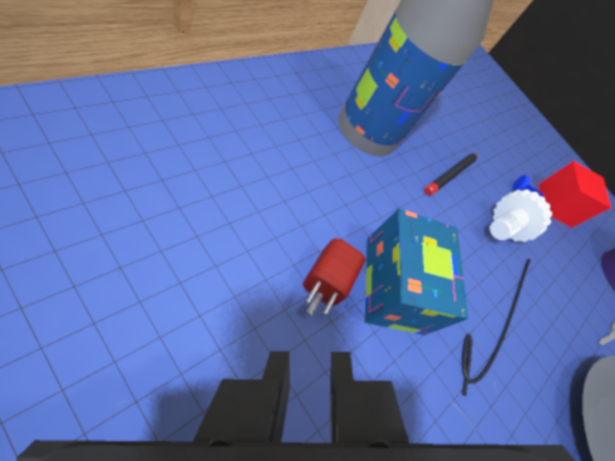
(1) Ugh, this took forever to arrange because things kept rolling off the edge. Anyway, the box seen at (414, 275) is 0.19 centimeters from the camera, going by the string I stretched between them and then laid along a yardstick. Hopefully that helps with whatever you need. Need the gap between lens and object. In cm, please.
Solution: That 0.19 centimeters doesn't fit this picture. I'd estimate 21.6 centimeters.
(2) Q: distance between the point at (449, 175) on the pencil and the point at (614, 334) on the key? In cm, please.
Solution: 22.7 centimeters.
